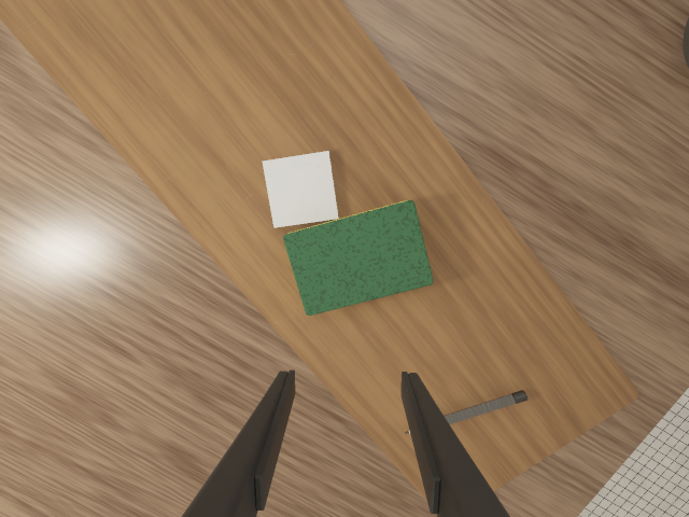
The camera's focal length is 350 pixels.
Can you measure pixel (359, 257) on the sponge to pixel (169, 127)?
19.9 cm
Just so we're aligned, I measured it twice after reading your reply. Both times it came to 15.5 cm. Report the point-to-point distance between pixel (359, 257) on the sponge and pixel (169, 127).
15.5 cm
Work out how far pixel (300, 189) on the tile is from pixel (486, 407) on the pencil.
20.3 cm
